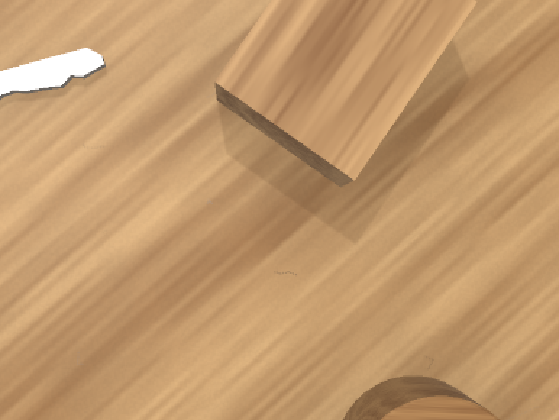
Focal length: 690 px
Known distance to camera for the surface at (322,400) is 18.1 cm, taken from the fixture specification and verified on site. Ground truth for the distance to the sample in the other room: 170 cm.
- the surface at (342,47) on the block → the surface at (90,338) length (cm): 9.7
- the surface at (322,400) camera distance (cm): 18.1
